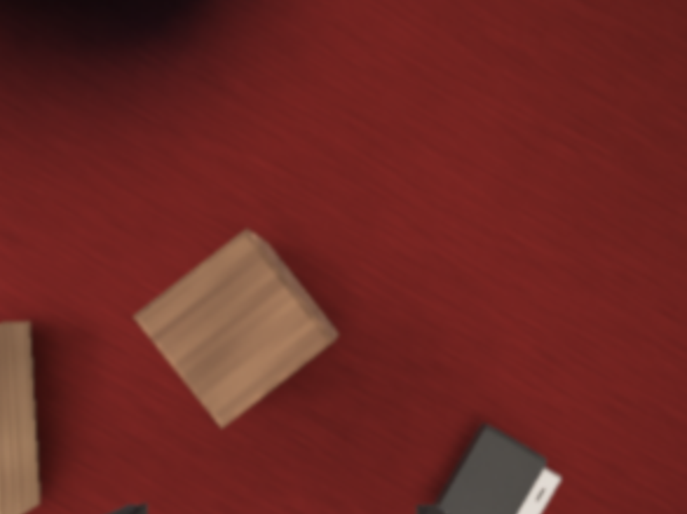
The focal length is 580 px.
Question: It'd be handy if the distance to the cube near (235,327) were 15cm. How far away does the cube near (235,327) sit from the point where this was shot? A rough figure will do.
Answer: 16cm

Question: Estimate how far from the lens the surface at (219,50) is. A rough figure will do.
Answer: 20cm

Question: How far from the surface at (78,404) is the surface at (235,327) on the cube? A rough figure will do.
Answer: 8cm

